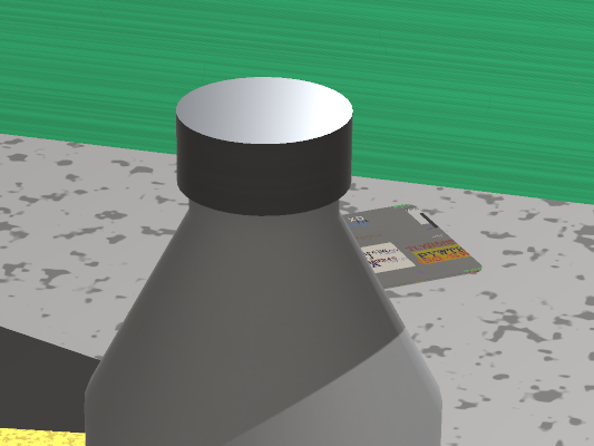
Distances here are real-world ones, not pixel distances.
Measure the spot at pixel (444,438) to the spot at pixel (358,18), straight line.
Approximately 51.2 cm.
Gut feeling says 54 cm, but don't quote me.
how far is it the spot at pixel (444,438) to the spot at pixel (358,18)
Approximately 51.2 cm.
